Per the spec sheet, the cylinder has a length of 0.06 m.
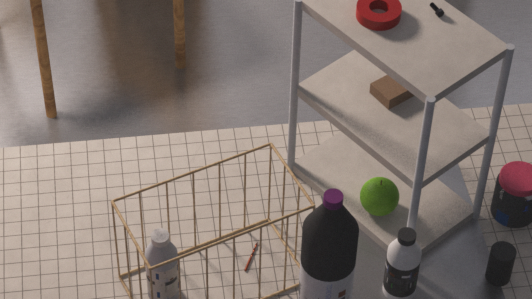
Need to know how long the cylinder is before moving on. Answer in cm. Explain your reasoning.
Actual size: about 6.0 cm (as stated)
There's nothing to calculate: the length is 6.0 cm.
